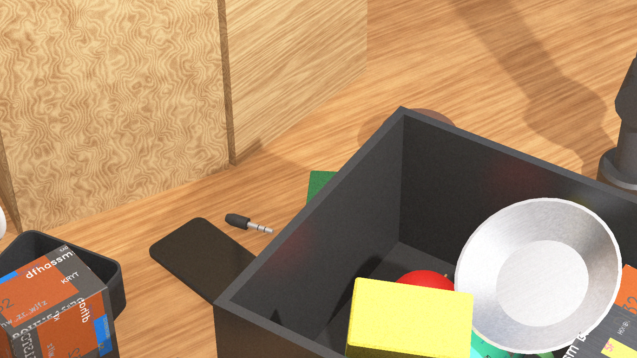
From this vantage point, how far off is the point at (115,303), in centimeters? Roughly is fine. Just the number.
126
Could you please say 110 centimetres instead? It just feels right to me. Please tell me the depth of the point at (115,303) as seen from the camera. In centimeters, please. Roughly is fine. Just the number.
126
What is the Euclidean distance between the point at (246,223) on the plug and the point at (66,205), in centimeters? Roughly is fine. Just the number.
19
